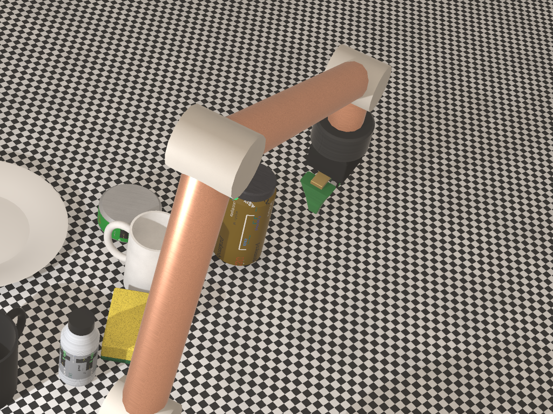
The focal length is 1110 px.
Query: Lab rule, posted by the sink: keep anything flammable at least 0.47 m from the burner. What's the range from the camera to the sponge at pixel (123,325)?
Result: 1.36 m
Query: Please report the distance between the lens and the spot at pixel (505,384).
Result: 1.44 m
